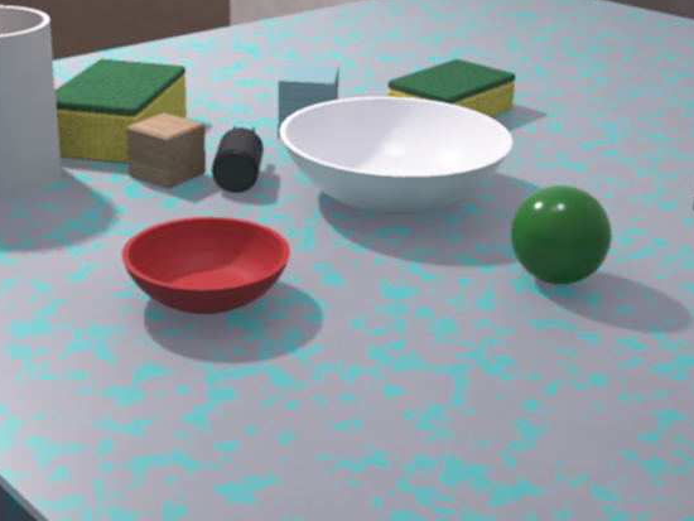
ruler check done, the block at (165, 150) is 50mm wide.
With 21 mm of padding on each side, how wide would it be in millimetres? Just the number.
92
